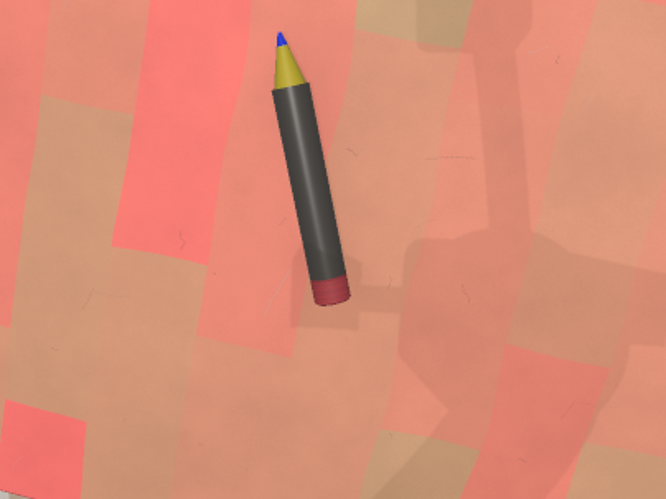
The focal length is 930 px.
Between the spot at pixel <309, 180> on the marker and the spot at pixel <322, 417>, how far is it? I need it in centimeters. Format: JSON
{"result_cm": 11.7}
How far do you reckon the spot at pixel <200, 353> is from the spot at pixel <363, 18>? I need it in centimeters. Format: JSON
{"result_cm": 17.2}
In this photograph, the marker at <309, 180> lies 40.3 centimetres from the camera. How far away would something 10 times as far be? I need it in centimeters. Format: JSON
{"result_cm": 403}
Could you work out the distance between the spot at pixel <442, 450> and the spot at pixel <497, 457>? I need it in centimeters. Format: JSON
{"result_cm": 2.5}
